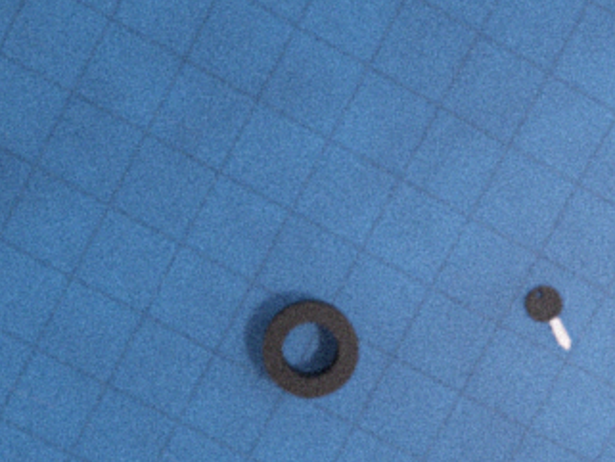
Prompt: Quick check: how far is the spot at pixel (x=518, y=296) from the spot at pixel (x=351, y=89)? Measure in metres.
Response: 0.155 m

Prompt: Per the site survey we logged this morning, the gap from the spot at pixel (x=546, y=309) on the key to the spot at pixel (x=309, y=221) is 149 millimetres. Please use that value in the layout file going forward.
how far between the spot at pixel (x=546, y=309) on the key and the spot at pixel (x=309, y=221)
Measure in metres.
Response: 0.149 m

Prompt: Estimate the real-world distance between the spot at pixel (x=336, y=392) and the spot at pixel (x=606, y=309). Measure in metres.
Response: 0.168 m

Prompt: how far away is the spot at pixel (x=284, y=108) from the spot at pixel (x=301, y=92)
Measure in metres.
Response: 0.013 m

